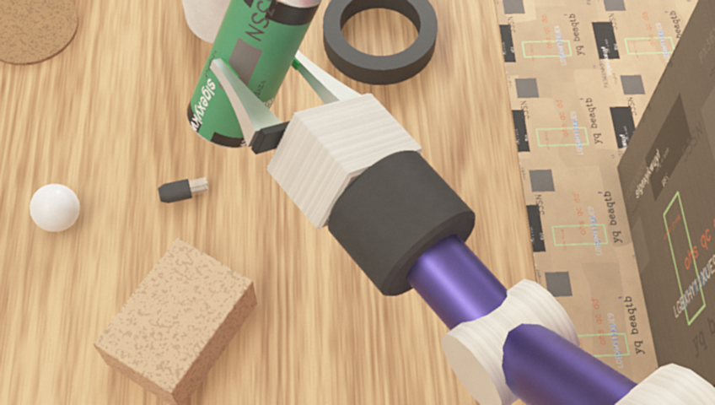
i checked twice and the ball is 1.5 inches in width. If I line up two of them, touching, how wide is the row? That comes to 3 inches.
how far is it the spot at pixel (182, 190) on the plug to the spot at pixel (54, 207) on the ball Measured in 3D, the distance from the spot at pixel (182, 190) on the plug to the spot at pixel (54, 207) on the ball is 4.2 inches.
